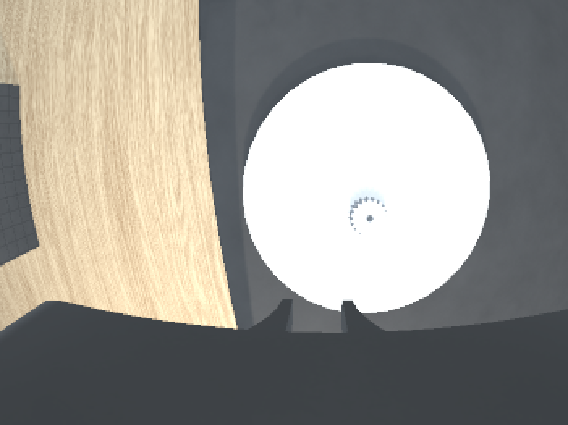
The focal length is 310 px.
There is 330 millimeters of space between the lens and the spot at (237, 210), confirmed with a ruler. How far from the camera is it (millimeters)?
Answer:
330 millimeters
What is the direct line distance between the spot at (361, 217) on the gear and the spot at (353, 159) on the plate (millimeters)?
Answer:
roughly 60 millimeters
